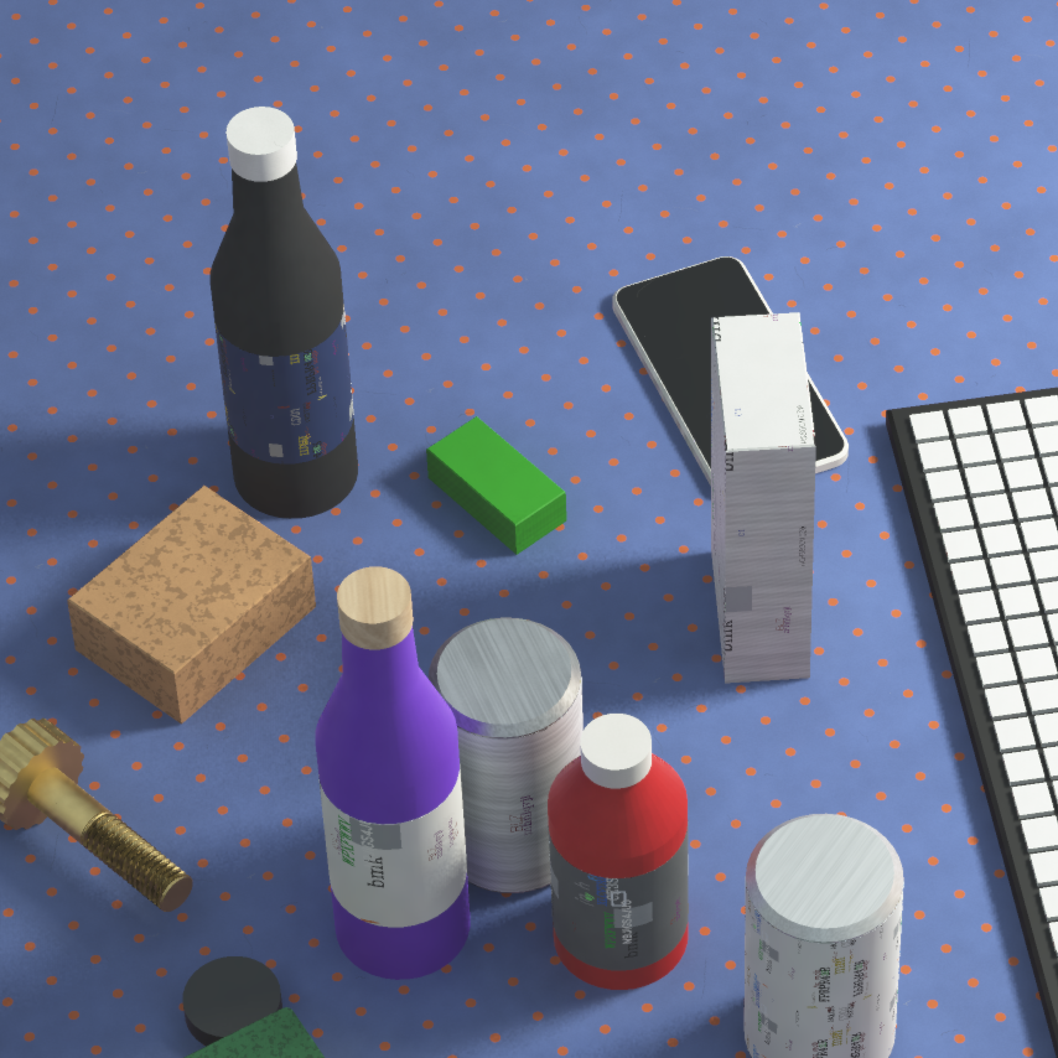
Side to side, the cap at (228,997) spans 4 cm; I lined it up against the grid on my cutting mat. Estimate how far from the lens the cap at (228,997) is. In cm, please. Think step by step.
Physical size = 4.0 cm (given)
Edges: (185, 1015), (271, 972)
Size in the image = √((271 − 185)² + (1015 − 972)²) = 96 px
Focal length ≈ 4640 px
Distance from the camera = focal length × physical size ÷ size in the image = 4640 × 4.0 ÷ 96 = 193.3 cm
